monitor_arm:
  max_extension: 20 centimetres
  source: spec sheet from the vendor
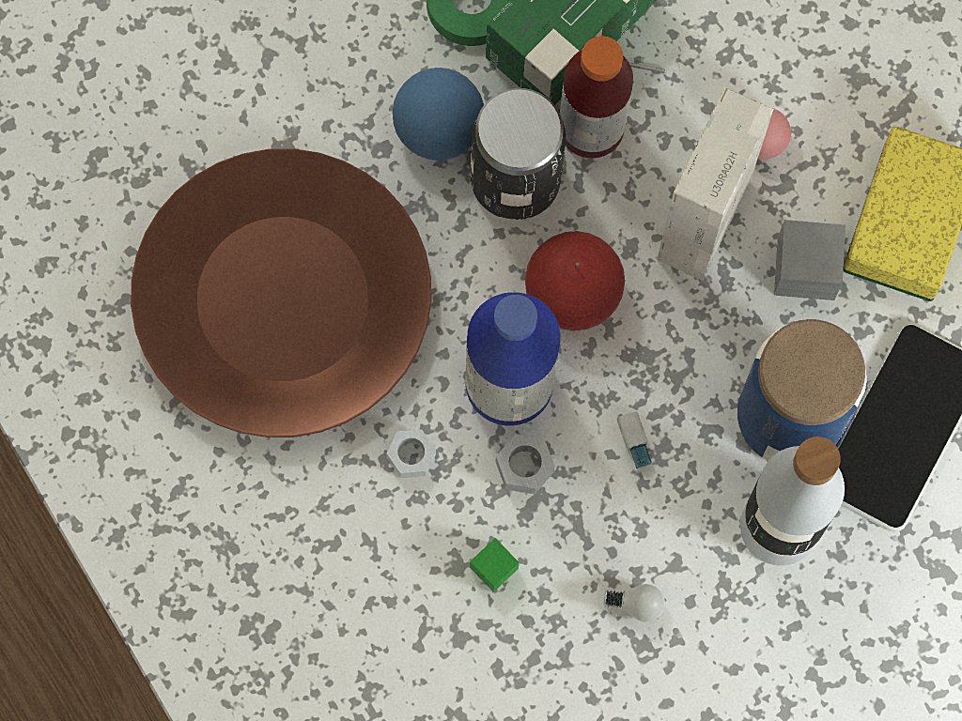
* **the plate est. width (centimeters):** 23
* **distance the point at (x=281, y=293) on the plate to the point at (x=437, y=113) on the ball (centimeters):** 18
